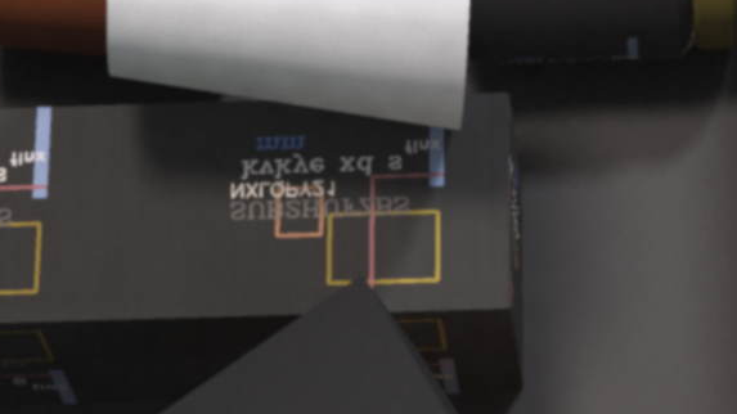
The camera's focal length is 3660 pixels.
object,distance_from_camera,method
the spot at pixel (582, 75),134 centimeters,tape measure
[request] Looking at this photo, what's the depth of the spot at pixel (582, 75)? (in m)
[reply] 1.34m.
